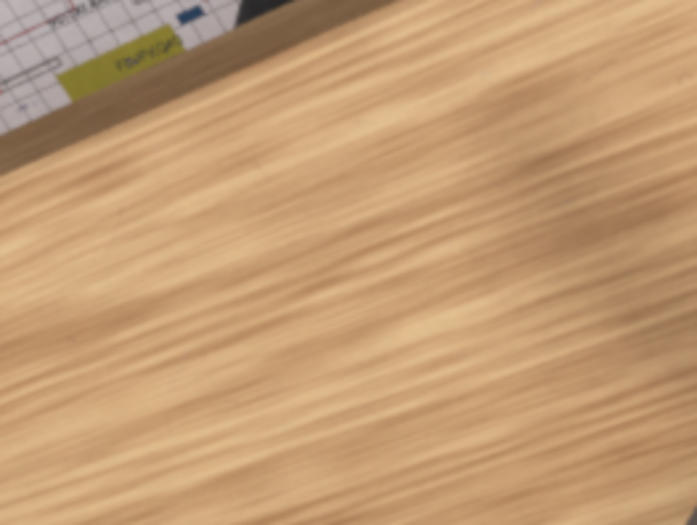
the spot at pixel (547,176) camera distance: 34 cm.
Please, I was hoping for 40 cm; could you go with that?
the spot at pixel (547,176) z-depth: 34 cm.
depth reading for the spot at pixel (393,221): 34 cm.
